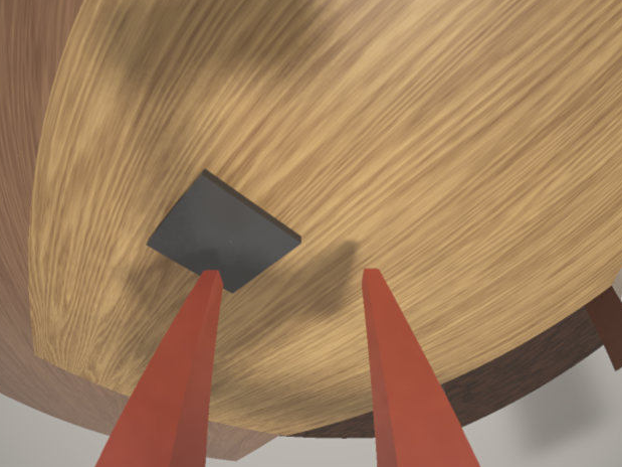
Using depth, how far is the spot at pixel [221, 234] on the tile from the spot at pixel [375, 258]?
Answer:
Close to 3.3 inches.
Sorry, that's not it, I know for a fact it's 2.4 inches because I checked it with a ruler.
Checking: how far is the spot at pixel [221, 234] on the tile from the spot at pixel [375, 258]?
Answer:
Using the given value, 2.4 inches.
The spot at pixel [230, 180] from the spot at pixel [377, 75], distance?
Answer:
2.2 inches
